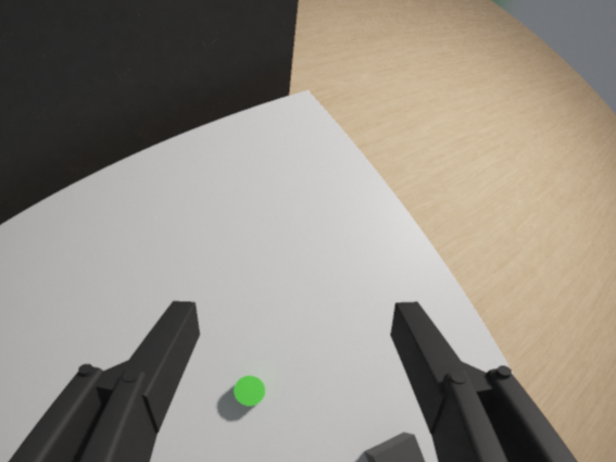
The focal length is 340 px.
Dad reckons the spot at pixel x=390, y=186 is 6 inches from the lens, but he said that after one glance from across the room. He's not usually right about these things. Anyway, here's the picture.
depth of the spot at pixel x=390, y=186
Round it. About 66 inches from the camera.
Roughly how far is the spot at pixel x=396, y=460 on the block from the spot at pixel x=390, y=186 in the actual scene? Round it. That's roughly 57 inches.
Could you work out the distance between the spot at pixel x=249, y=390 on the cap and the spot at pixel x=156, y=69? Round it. The distance is about 20 inches.
